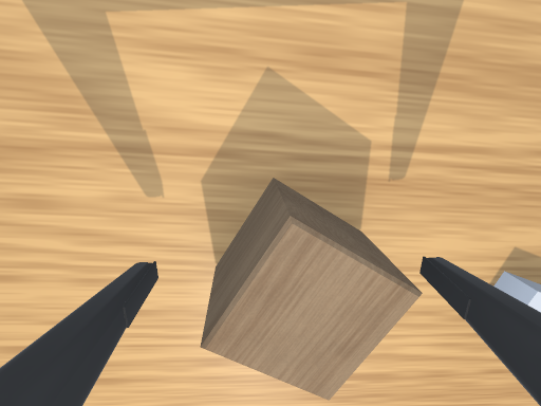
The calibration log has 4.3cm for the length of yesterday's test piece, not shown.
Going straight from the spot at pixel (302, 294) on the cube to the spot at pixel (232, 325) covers 2.3cm.
